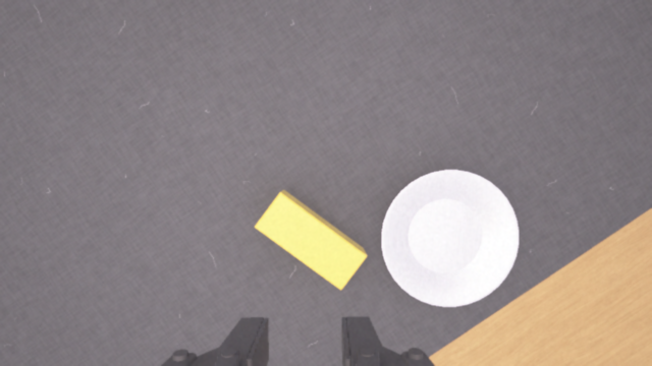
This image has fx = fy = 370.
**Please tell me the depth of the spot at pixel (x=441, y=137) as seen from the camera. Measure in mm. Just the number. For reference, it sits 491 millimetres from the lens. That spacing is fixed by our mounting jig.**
491

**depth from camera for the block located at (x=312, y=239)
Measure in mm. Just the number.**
447

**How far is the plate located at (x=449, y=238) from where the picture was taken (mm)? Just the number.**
493

